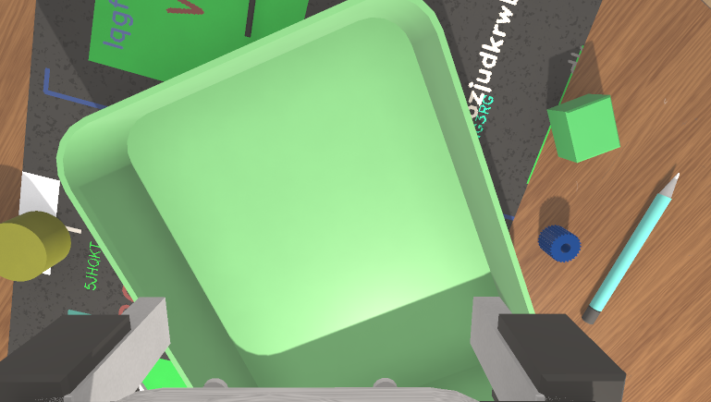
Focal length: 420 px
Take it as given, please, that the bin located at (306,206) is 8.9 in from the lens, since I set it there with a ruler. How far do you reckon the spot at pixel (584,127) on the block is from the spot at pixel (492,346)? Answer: I get 6.1 in.
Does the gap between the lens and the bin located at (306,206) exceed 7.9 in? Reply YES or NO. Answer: YES
